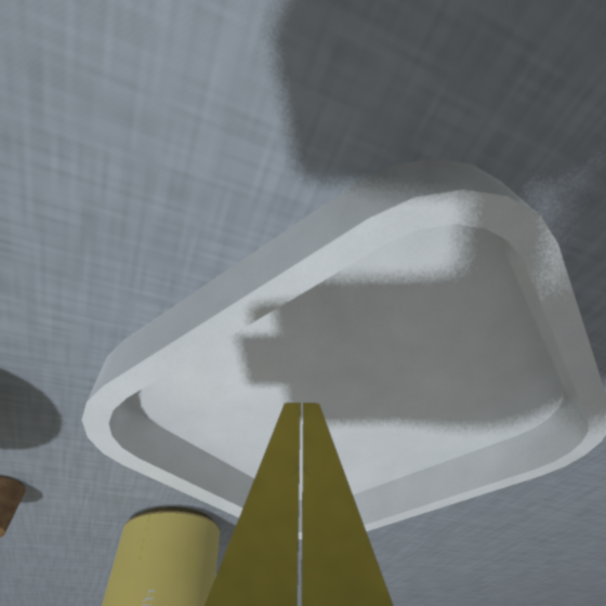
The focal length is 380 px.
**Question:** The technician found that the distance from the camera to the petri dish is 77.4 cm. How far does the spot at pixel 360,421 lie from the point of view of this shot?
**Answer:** Roughly 16.2 cm from the viewpoint.

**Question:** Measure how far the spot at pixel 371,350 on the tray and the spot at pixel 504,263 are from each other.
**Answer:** They're about 5 cm apart.

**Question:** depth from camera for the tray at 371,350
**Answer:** Maybe 13.4 cm.

